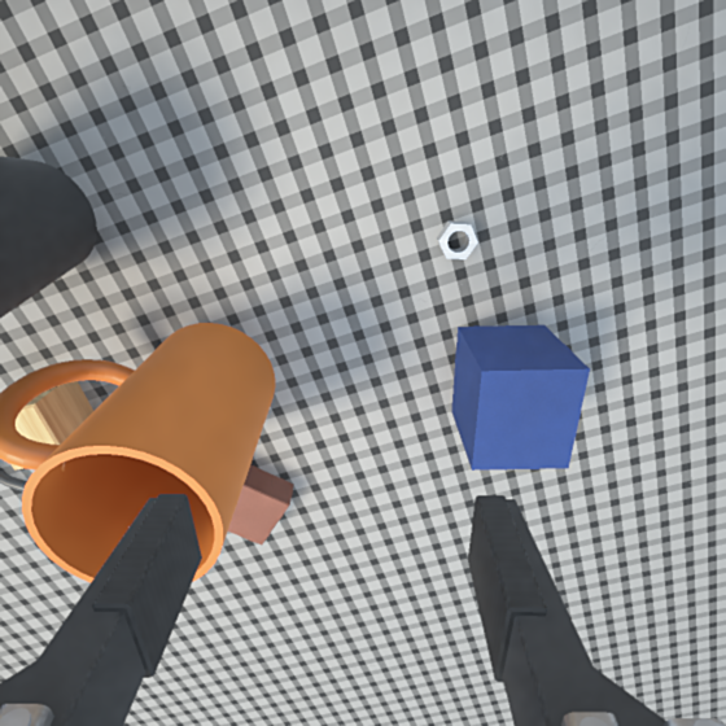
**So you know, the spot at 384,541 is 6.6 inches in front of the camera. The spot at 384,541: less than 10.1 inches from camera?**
Yes.

